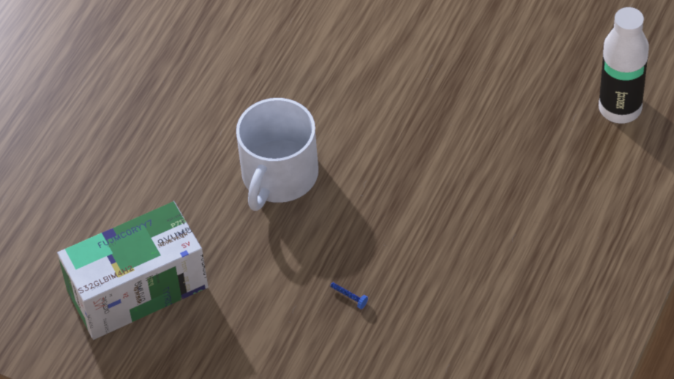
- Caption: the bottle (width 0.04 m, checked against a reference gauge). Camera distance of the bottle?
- ~2.01 m
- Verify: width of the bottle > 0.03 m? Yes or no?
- Yes
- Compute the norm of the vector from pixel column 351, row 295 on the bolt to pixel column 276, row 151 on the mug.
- ~0.18 m
